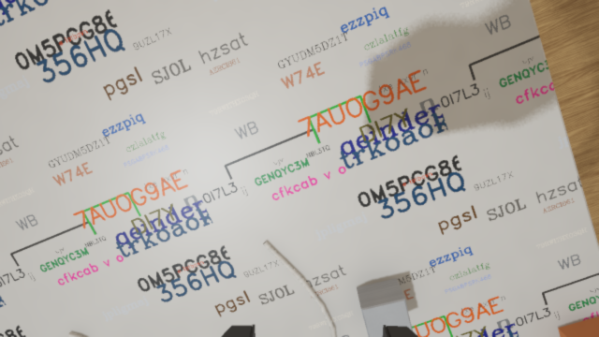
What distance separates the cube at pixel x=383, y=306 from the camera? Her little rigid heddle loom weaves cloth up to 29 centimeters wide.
About 27 centimeters
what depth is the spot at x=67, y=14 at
About 26.3 centimeters
